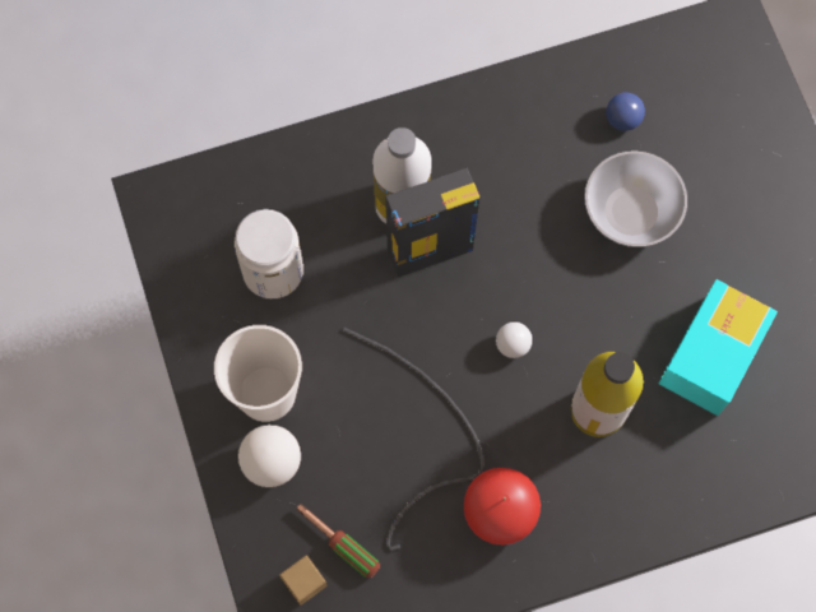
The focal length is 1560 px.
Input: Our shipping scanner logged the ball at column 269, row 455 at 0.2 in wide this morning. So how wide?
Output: It looks closer to 0.2 ft, so I'd double-check that 0.2 in.
